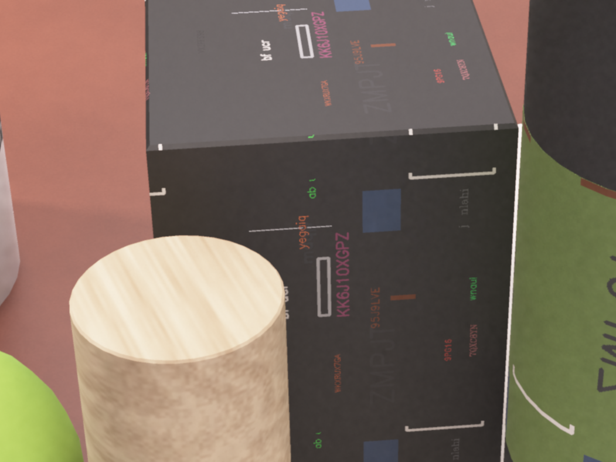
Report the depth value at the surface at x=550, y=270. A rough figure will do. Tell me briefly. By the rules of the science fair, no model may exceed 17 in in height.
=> 12 in, roughly.
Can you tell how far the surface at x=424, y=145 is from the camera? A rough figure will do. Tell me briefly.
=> Roughly 13 in from the viewpoint.
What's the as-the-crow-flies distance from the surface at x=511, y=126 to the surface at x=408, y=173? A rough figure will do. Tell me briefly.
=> About 1 in.
